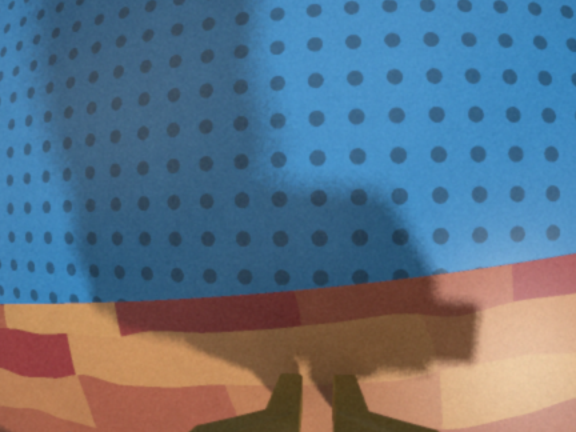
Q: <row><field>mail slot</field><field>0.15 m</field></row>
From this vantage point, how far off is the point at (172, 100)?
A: 0.147 m
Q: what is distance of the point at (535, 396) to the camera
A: 0.122 m
